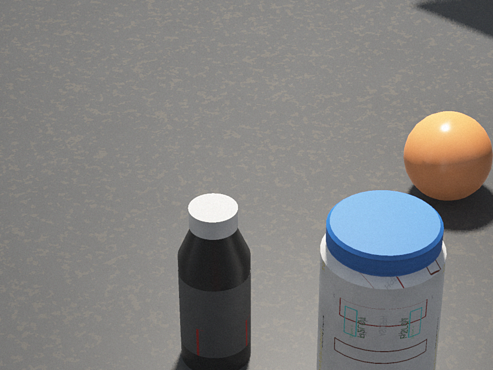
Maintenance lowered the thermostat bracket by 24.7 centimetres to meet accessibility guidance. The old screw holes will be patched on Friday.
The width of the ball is 6.4 centimetres.
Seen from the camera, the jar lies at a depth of 84.2 centimetres.
